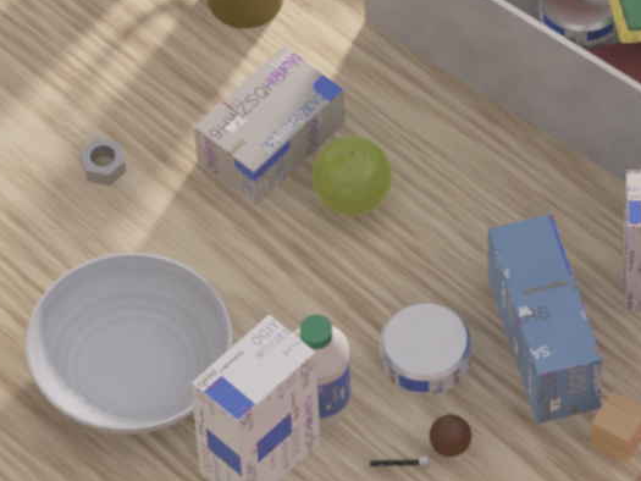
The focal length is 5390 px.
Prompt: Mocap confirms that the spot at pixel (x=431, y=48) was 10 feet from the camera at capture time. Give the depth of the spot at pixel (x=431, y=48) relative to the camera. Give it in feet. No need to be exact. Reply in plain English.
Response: The camera is separated from the spot at pixel (x=431, y=48) by 10 feet.

